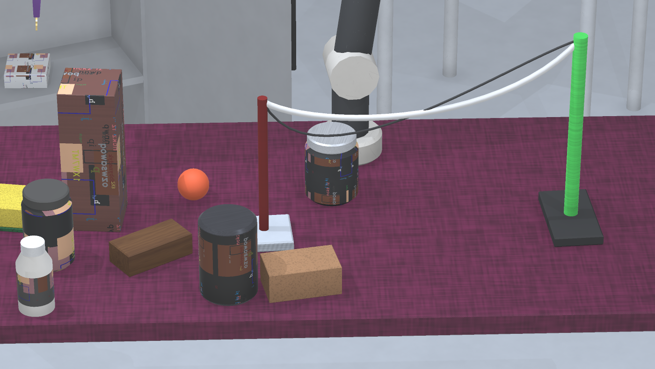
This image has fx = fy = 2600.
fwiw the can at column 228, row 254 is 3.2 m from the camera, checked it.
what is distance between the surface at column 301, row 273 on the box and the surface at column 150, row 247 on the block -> Approximately 0.2 m
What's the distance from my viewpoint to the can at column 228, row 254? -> 3.2 m
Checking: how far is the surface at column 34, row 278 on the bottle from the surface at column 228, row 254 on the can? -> Approximately 0.24 m
